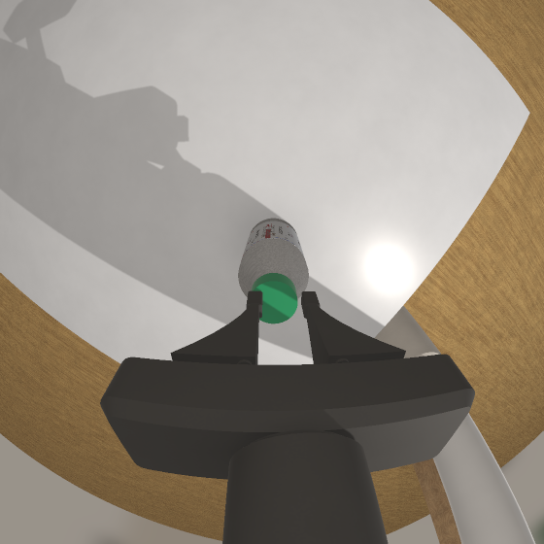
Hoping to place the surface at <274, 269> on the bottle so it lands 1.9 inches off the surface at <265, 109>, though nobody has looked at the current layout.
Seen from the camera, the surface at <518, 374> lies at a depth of 60 inches.
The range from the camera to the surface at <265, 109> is 9.6 inches.
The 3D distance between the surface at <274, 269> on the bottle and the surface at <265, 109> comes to 6.7 inches.
